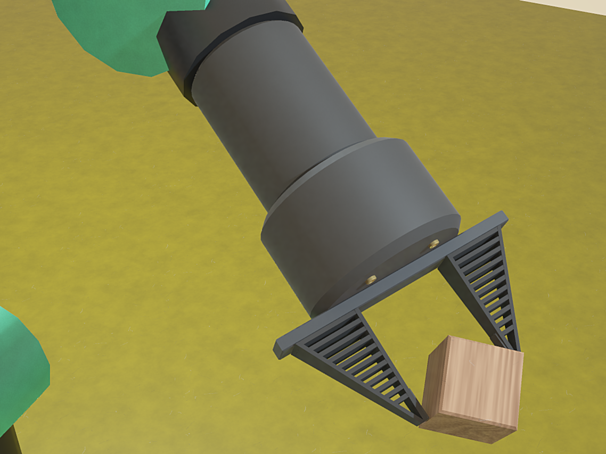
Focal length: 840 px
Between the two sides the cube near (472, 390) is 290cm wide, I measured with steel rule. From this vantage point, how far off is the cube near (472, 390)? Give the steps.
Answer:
290cm can't be right, so I'll go by the picture.
Physical size ≈ 4.3 cm
Opposite edges: (425, 379), (519, 400)
Size in pixels = sqrt((519 - 425)^2 + (400 - 379)^2) = 96 px
Depth = focal length * physical size / size in pixels = 840 * 4.3 / 96 = 37.6 cm
